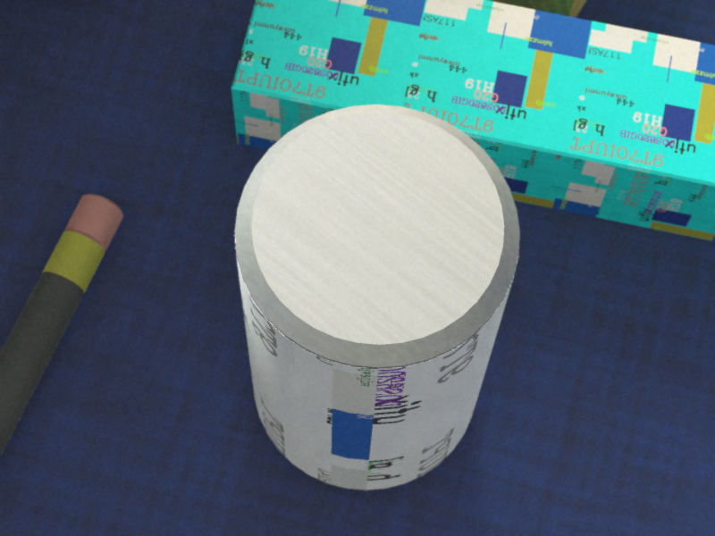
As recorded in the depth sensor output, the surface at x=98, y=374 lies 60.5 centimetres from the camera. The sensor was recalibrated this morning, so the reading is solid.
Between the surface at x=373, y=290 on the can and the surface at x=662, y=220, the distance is 20 centimetres.
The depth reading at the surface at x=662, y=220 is 62.1 centimetres.
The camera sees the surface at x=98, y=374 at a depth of 60.5 centimetres.
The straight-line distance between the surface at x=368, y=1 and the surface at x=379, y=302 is 18.9 centimetres.
